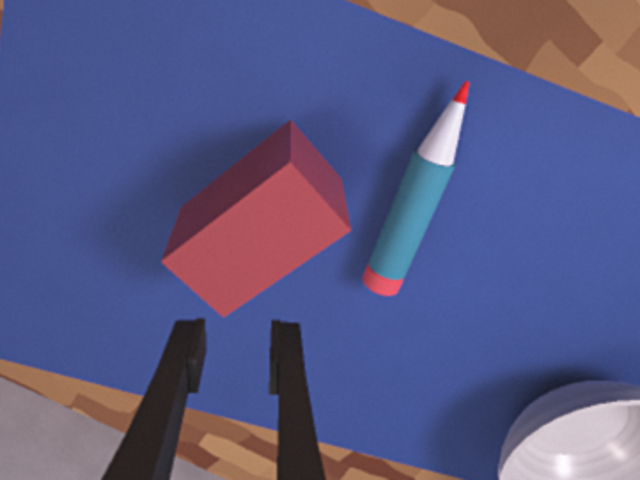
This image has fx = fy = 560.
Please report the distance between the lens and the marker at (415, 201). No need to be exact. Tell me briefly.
That's 9in.
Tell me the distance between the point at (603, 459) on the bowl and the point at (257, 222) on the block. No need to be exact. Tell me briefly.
About 10in apart.
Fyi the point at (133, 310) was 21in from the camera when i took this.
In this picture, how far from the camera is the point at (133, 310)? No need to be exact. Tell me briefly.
That's given as 21in.
